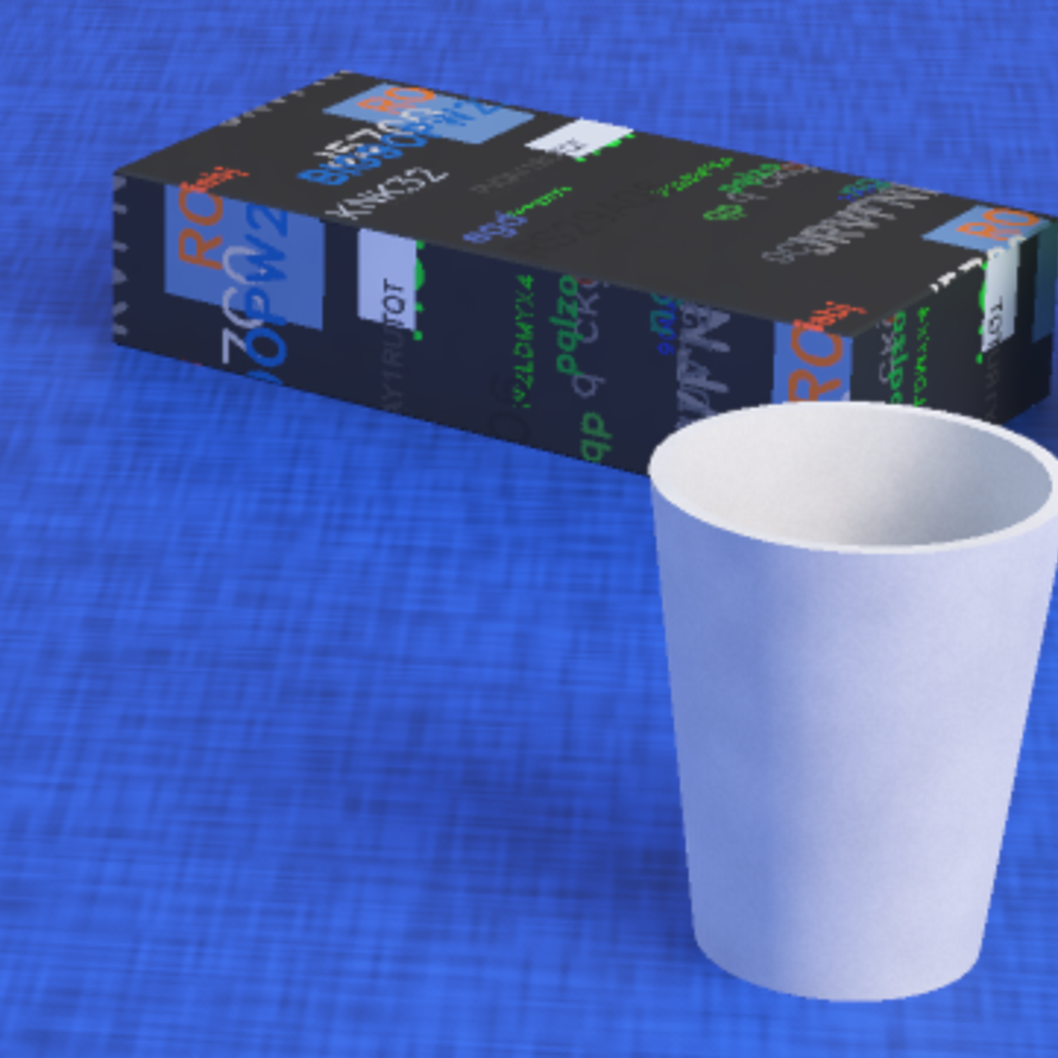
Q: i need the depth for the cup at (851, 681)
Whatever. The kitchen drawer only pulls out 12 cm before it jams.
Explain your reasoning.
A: Physical size ≈ 5.6 cm
Opposite edges: (672, 701), (1027, 701)
Size in pixels = 1027 - 672 = 355 px
Focal length ≈ 5390 px
Depth = focal length · physical size / size in pixels = 5390 · 5.6 / 355 = 85.0 cm
